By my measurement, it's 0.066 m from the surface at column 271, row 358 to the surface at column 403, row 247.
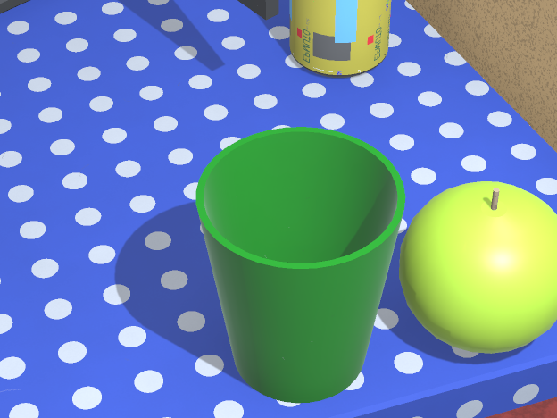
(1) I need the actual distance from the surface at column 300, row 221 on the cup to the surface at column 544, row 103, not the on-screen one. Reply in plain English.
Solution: The direct distance between the surface at column 300, row 221 on the cup and the surface at column 544, row 103 works out to 0.145 m.
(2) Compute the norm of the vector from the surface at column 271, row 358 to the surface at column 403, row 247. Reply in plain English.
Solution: The straight-line distance between the surface at column 271, row 358 and the surface at column 403, row 247 is 0.066 m.
